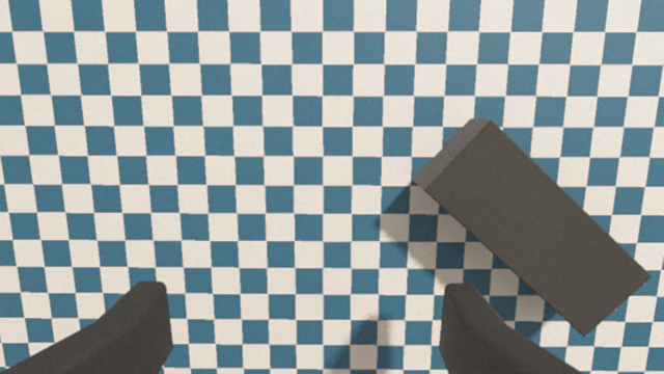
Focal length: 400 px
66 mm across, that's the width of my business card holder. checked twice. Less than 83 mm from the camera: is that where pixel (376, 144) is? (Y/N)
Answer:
N
